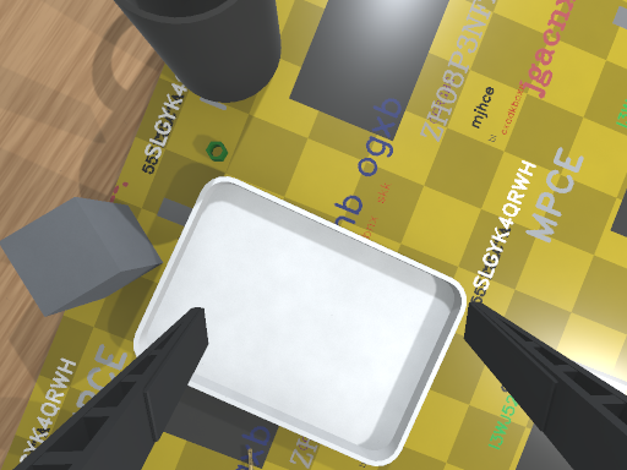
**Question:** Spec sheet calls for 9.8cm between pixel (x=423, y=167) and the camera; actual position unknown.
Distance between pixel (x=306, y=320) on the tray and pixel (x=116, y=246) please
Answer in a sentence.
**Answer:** The distance from pixel (x=306, y=320) on the tray to pixel (x=116, y=246) is 13.4cm.

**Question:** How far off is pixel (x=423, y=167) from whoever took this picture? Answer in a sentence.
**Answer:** Pixel (x=423, y=167) sits 22.4cm from the camera.

